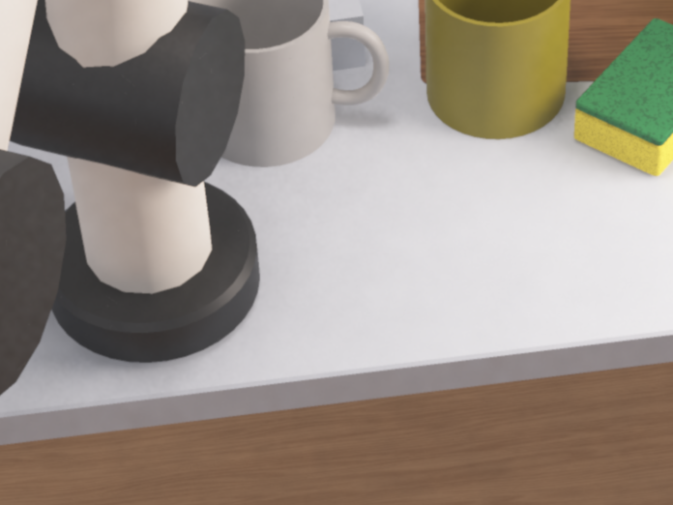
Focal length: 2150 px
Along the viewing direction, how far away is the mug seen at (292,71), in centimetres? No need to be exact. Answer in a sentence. The depth of the mug seen at (292,71) is 131 centimeters.
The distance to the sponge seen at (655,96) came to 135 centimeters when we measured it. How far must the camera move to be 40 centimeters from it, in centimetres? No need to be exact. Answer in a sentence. That would be 95 centimeters.
